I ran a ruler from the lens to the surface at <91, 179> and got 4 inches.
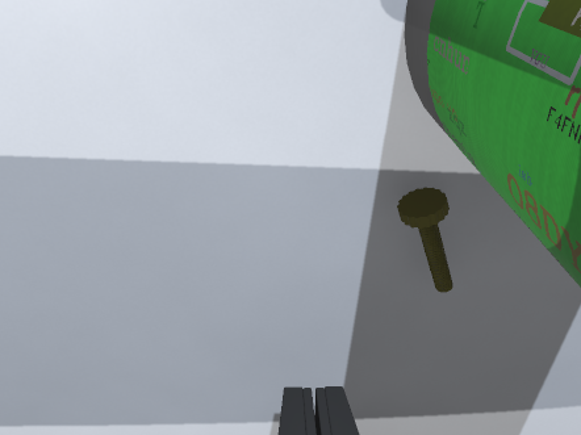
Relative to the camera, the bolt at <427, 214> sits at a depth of 4 inches.
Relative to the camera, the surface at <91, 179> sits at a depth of 4 inches.
